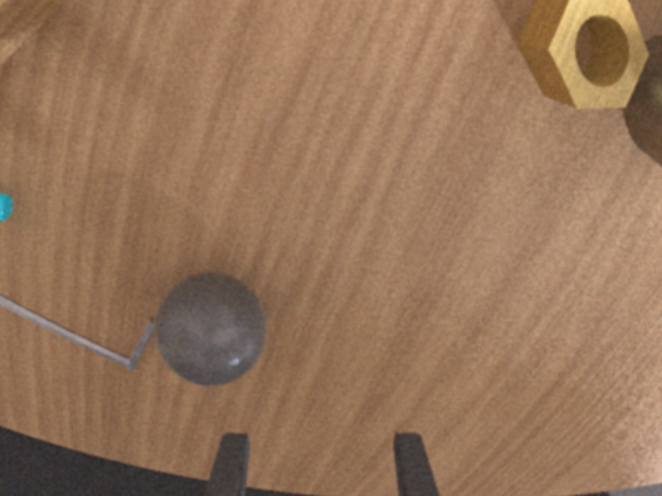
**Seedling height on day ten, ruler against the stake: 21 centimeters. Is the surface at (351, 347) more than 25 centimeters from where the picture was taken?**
No

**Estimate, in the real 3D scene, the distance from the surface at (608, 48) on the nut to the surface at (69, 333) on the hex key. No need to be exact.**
Around 24 centimeters

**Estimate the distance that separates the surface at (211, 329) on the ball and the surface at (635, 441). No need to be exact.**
Around 37 centimeters

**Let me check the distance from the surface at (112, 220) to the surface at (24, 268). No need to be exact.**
Around 5 centimeters

